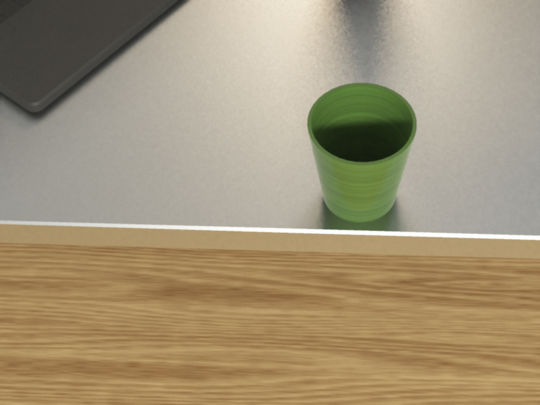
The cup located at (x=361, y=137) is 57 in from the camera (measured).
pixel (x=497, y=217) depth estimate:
56 in
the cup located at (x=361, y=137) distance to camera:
57 in
